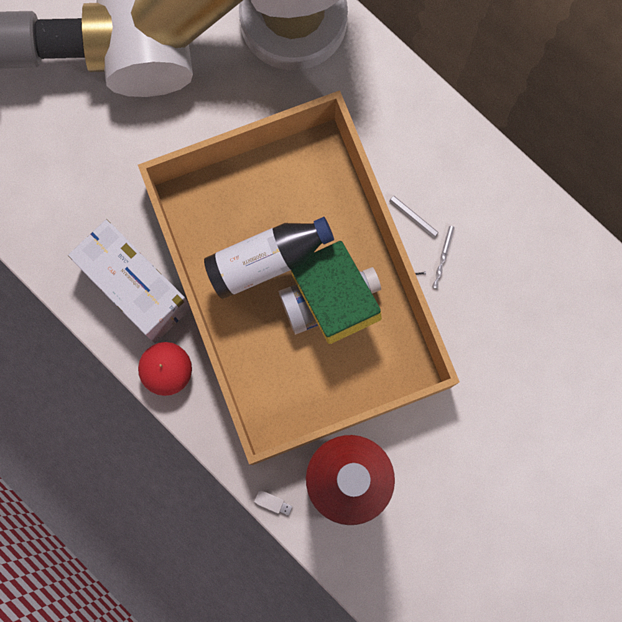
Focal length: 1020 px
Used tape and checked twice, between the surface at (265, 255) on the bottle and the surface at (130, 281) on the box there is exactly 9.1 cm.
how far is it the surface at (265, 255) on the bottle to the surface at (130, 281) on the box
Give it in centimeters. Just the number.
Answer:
9.1
